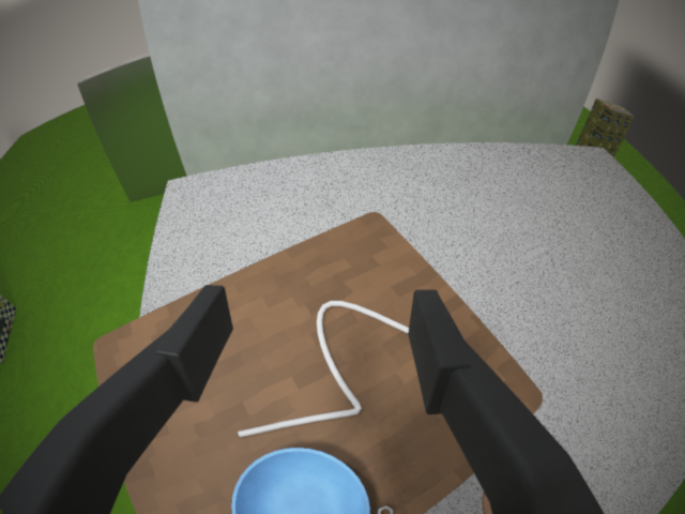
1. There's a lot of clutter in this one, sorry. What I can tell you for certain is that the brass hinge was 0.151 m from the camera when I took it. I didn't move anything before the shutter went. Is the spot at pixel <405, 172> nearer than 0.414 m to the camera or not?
no
